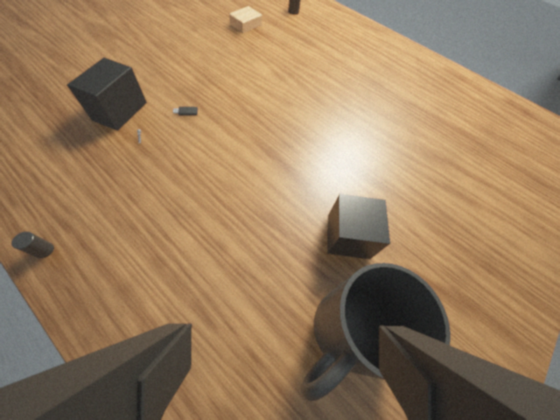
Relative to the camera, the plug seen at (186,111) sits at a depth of 0.354 m.
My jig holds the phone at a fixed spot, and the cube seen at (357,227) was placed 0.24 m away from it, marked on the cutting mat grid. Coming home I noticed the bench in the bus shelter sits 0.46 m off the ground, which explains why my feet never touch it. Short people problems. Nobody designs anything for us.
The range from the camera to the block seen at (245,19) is 0.449 m.
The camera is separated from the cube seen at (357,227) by 0.24 m.
